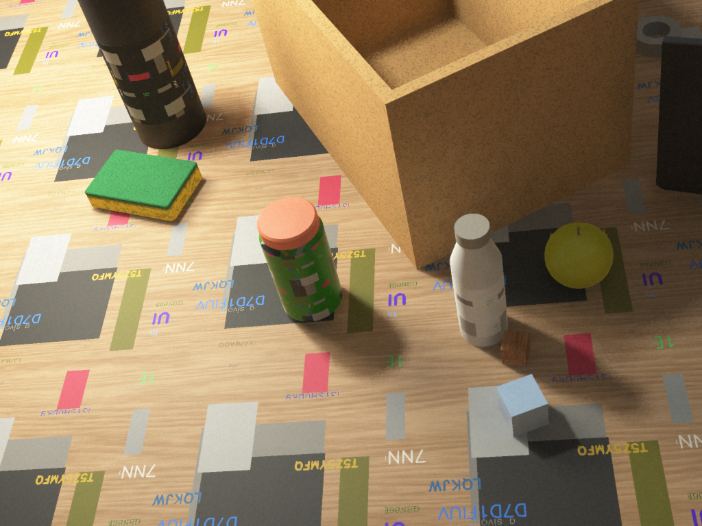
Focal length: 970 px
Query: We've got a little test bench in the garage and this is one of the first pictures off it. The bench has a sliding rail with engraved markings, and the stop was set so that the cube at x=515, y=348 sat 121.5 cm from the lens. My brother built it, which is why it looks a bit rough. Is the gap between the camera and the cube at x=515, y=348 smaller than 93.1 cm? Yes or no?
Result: no
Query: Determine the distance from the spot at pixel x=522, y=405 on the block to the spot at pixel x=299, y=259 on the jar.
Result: 33.1 cm
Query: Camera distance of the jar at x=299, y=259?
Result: 123.5 cm
